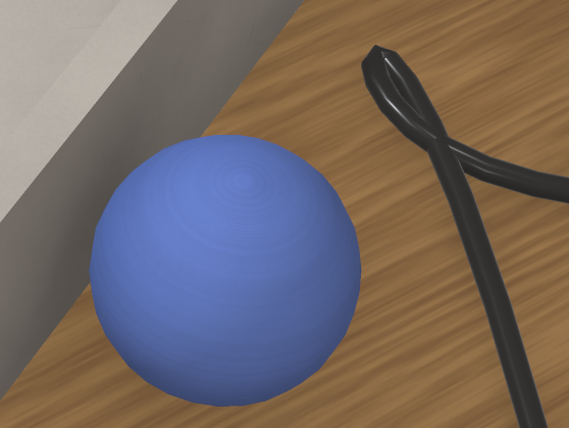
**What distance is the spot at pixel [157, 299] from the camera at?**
0.737 metres

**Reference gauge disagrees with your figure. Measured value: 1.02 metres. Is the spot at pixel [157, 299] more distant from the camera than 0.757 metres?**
yep

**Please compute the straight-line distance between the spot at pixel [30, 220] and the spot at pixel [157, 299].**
0.048 metres

